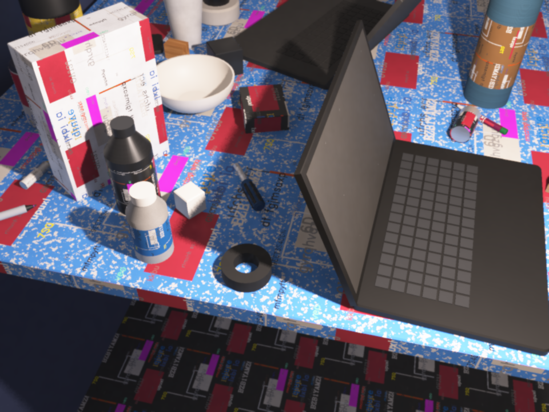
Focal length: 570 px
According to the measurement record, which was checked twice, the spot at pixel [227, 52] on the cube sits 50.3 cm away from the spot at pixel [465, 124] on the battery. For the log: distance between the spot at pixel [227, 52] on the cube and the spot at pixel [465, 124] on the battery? 50.3 cm
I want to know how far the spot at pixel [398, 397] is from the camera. about 190.3 cm
